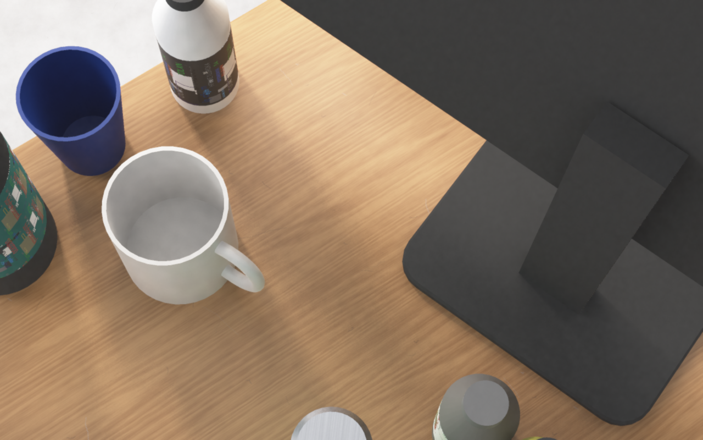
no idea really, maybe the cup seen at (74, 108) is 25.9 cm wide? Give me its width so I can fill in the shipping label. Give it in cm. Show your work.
Distance from the camera ≈ 96.9 cm
Edge pixels: (34, 59), (124, 151)
Size in pixels = sqrt((124 - 34)^2 + (151 - 59)^2) = 129 px
Focal length ≈ 1280 px
True size = distance from the camera * size in pixels / focal length = 96.9 * 129 / 1280 = 9.8 cm
